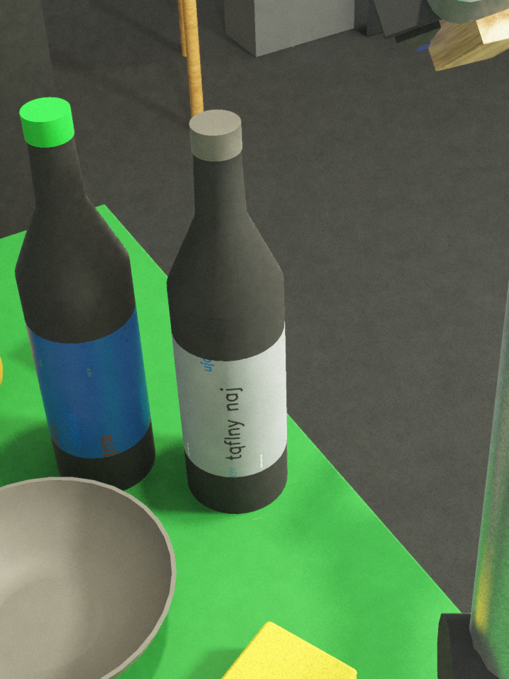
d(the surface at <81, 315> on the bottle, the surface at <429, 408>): 1112 mm.
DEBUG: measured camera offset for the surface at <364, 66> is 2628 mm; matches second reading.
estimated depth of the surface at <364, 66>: 2628 mm.
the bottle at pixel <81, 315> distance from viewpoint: 698 mm.
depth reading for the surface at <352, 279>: 1992 mm.
